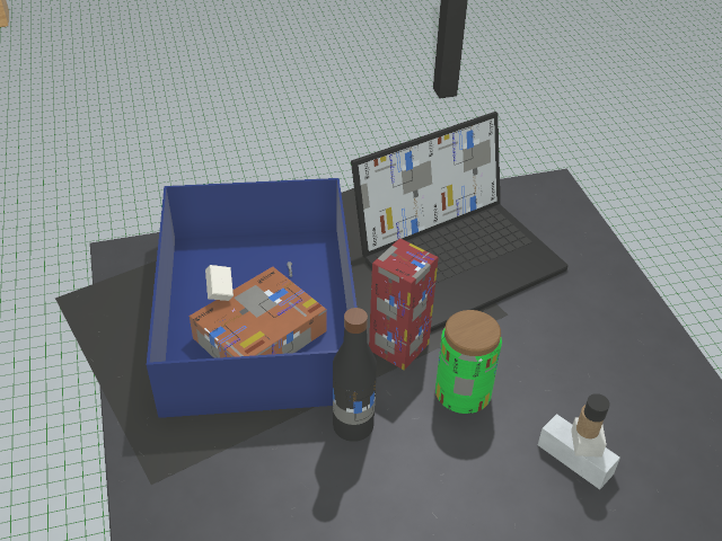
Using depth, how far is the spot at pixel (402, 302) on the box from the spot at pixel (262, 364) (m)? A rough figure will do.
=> About 0.2 m.
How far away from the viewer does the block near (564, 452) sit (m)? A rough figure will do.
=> Somewhere near 1.2 m.
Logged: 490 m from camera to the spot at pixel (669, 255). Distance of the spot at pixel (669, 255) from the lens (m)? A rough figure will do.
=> Roughly 2.8 m. The 490 m figure must have the wrong number or unit.
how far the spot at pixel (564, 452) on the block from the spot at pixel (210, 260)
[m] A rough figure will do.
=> roughly 0.7 m
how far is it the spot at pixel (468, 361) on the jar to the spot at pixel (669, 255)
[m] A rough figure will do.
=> It's about 1.8 m.
